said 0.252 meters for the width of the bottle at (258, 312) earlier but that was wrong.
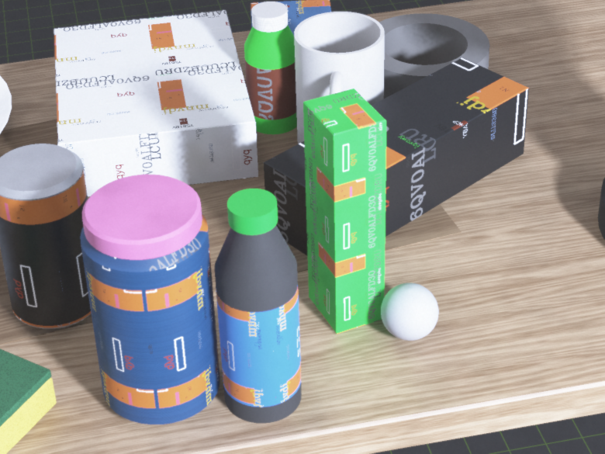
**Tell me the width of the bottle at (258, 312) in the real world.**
0.051 meters

